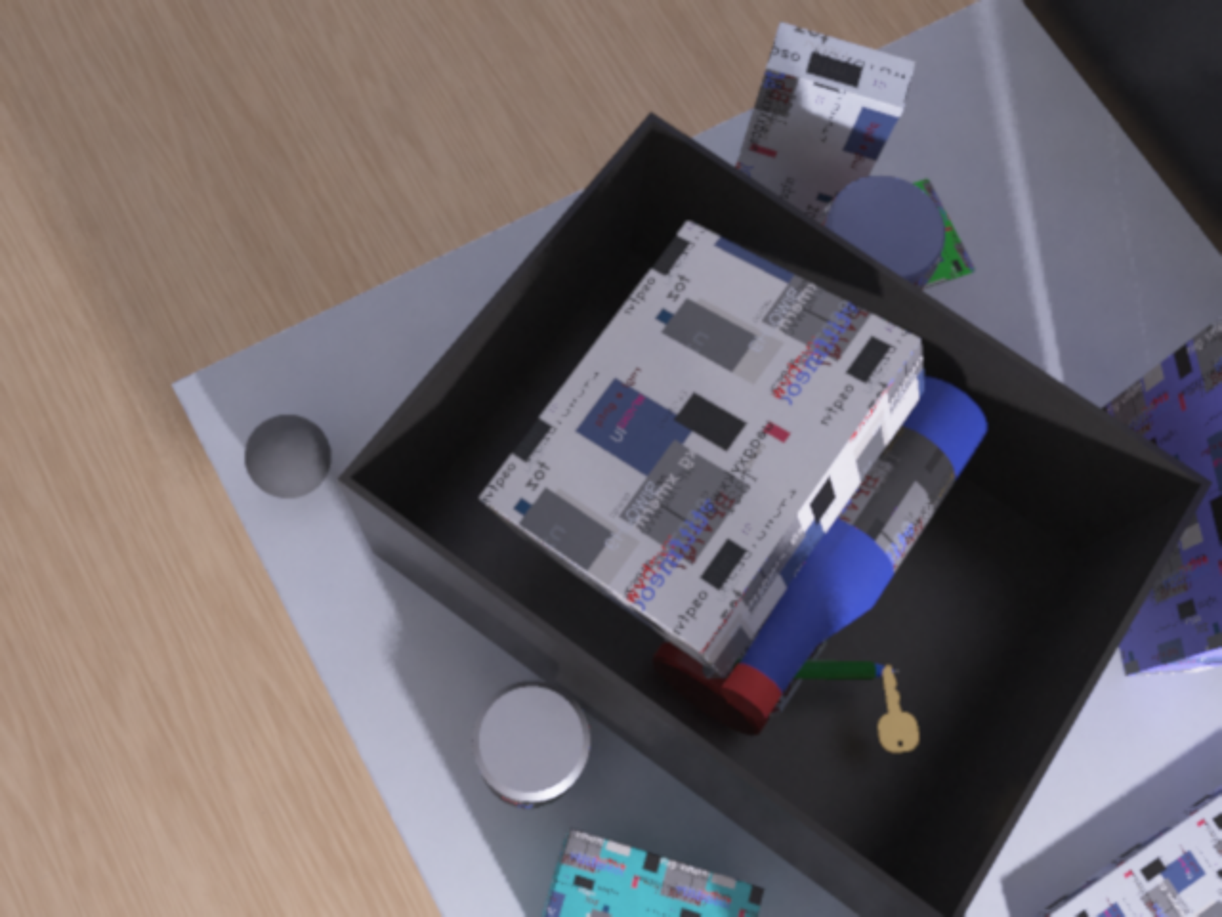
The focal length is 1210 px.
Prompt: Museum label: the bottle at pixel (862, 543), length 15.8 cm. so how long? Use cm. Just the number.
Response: 15.8

